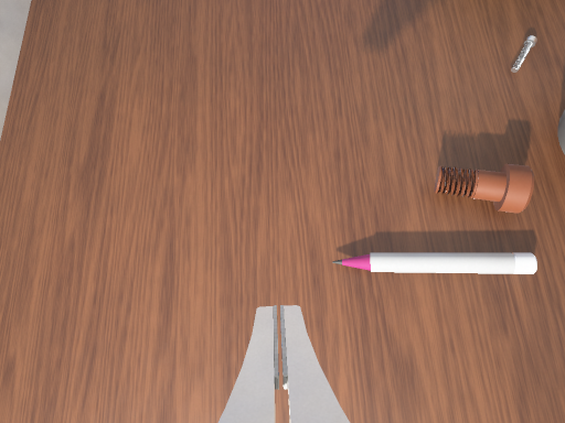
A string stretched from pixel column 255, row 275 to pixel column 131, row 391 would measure 10.1 centimeters.
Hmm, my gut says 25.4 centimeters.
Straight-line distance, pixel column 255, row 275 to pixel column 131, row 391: 10.1 centimeters.
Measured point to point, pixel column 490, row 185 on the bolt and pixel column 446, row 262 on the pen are 4.5 centimeters apart.
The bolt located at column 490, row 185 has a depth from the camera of 18.1 centimeters.
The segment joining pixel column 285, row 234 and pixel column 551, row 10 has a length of 21.7 centimeters.
